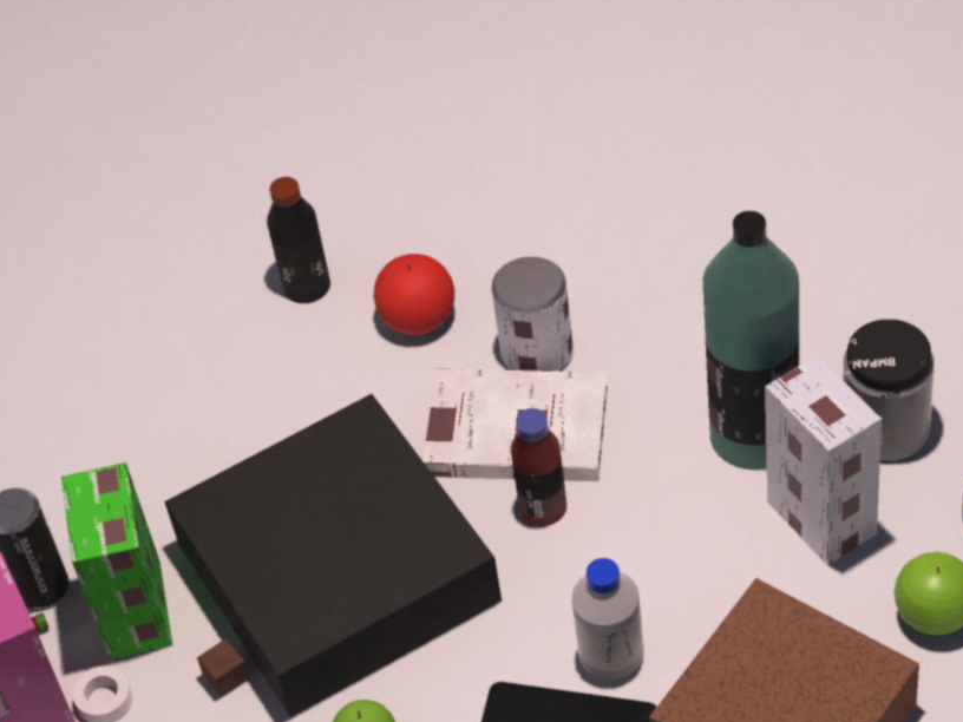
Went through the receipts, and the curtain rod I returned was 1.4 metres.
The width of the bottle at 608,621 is 0.06 metres.
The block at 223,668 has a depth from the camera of 2.37 metres.
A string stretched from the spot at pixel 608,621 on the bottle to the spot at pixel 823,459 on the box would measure 0.24 metres.
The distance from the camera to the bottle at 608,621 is 2.29 metres.
